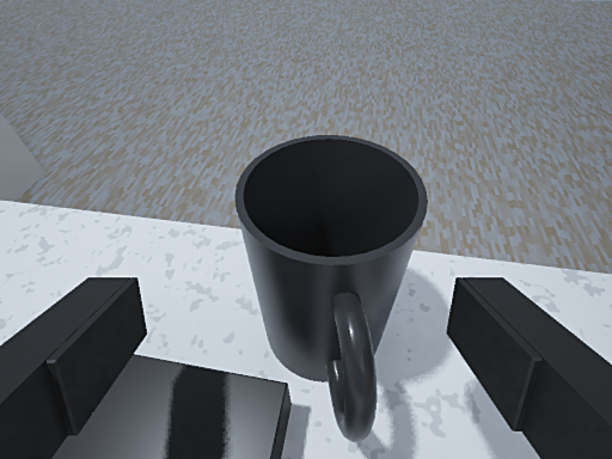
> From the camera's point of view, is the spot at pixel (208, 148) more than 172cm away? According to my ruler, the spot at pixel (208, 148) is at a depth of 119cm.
No
